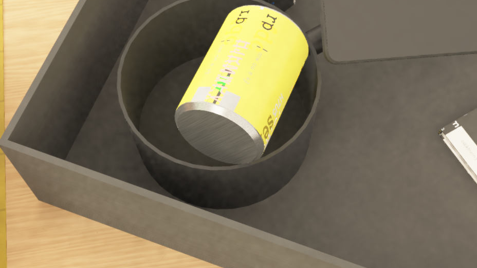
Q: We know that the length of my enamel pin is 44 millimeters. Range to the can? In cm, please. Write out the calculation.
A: Real size ~ 12.6 cm
Edges: (207, 155), (279, 12)
Apparent size = sqrt((279 - 207)**2 + (155 - 12)**2) = 160 px
Focal length ~ 760 px
Distance from the camera = focal length * real size / apparent size = 760 * 12.6 / 160 = 59.9 cm
